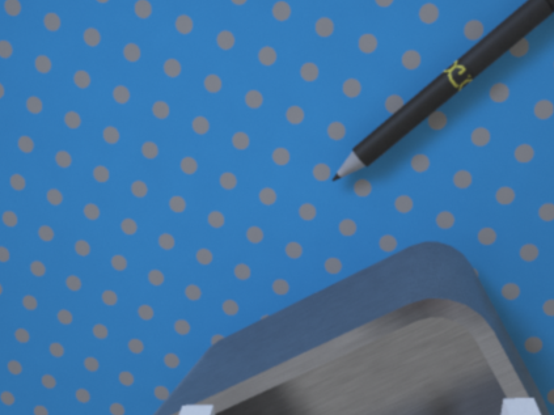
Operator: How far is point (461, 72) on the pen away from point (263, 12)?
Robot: Approximately 9.3 centimetres.
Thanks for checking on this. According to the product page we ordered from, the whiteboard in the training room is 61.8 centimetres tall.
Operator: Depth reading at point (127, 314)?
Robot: 27.8 centimetres.
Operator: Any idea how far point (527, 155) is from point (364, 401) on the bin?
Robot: roughly 14.6 centimetres
